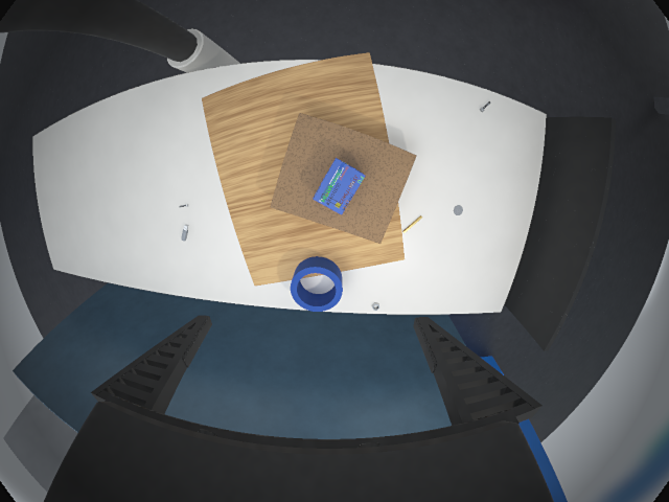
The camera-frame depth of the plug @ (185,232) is 48 cm.
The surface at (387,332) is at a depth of 82 cm.
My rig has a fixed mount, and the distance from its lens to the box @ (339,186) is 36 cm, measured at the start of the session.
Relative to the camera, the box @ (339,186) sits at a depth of 36 cm.
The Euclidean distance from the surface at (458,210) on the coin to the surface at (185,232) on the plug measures 57 cm.
